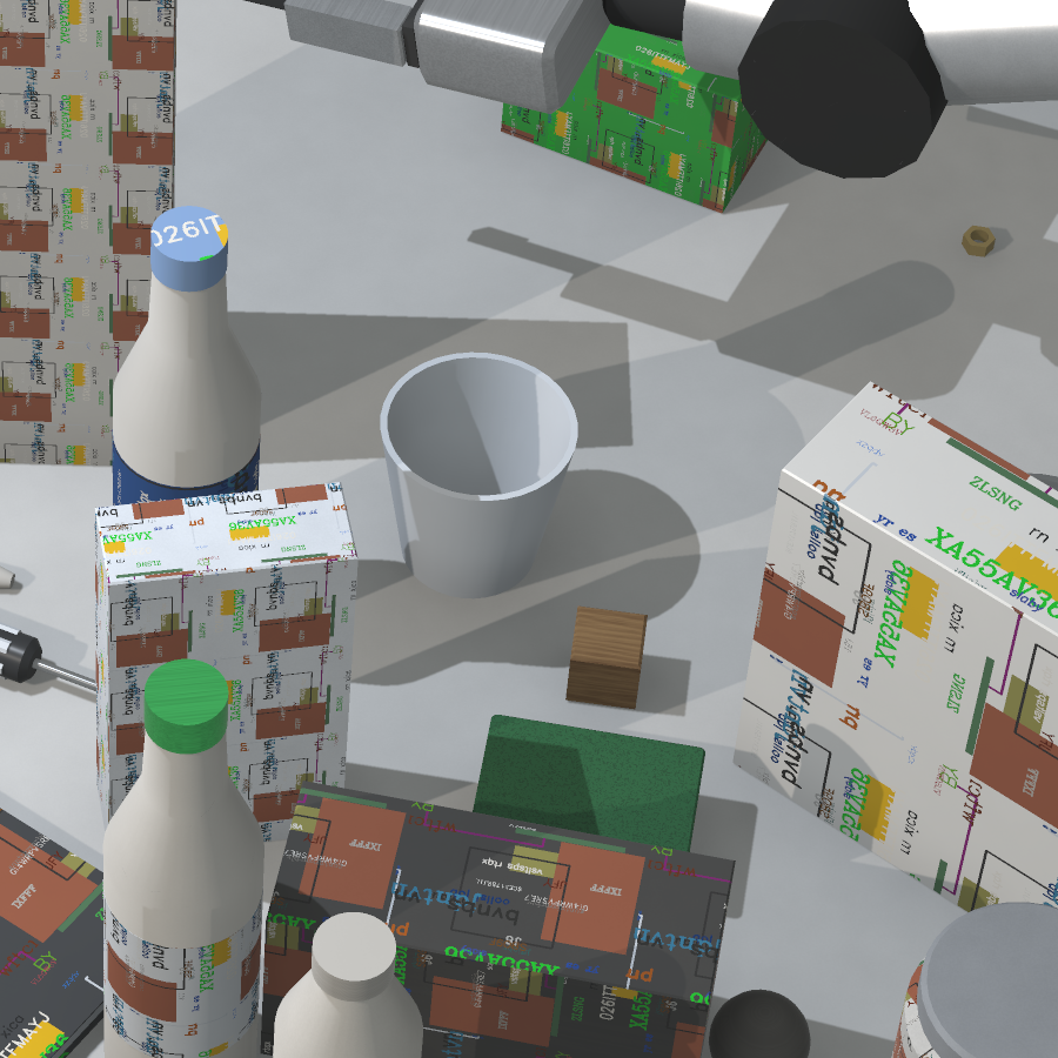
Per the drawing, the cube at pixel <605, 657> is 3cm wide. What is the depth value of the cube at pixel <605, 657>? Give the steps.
Physical span = 3.0 cm (as stated)
Endpoints: (572, 653), (641, 662)
Span in pixels = √((641 - 572)² + (662 - 653)²) = 70 px
Focal length ≈ 4600 px
Depth = focal length · physical span / span in pixels = 4600 · 3.0 / 70 = 197.1 cm
